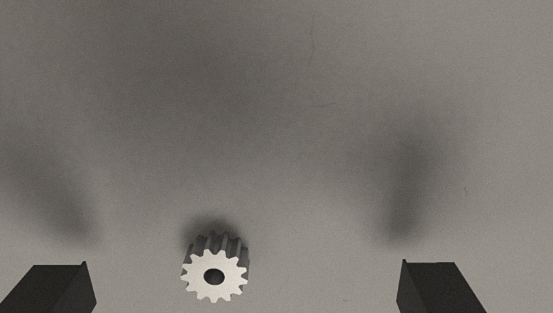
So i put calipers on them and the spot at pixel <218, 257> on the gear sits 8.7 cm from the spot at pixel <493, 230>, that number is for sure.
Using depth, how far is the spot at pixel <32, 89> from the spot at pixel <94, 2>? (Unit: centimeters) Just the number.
3
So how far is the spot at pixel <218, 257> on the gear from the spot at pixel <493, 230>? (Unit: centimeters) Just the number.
8.7
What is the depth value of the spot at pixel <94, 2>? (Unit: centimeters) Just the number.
9.5
